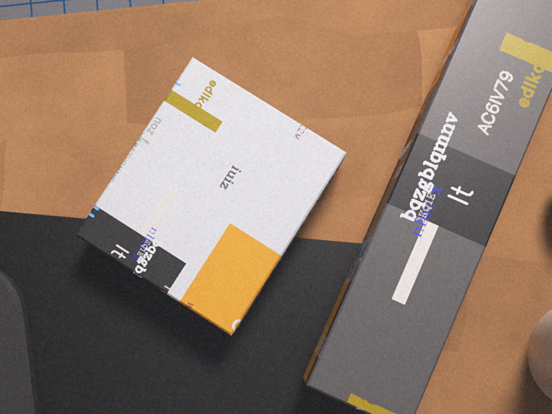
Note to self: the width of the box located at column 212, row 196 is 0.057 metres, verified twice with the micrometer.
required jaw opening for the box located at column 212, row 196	0.057 metres.
